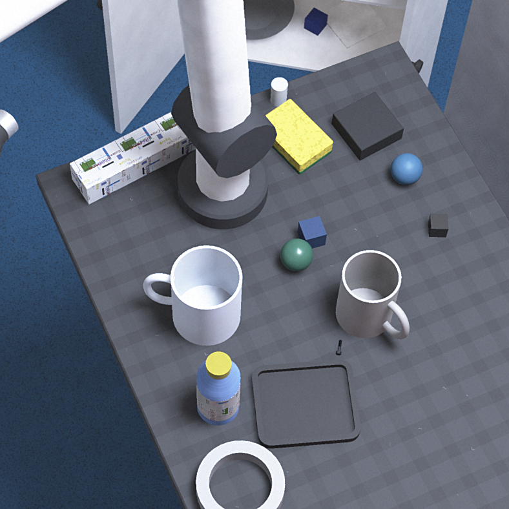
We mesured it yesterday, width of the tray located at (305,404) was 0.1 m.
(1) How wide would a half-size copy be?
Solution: 0.05 m.
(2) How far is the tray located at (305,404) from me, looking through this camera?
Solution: Roughly 1.41 m.
